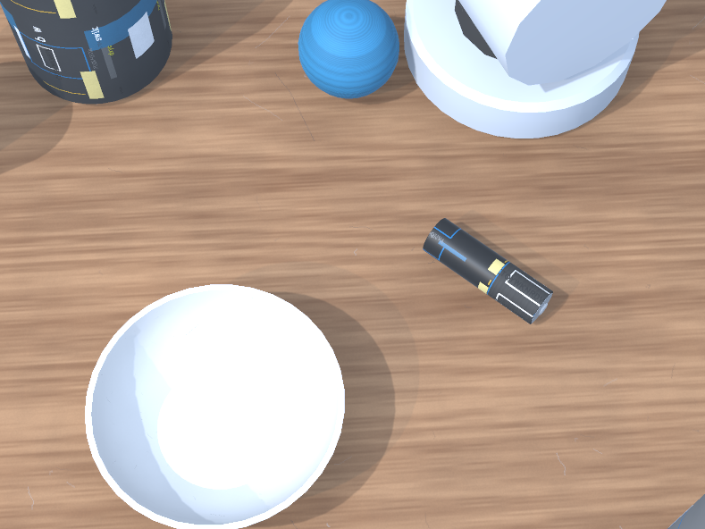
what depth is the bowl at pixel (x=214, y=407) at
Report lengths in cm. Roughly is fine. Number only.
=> 59
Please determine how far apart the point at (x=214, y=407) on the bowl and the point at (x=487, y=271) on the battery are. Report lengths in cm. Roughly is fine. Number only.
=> 16
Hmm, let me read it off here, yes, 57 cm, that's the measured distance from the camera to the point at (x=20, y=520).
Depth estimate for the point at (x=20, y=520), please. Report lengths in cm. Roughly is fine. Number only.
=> 57
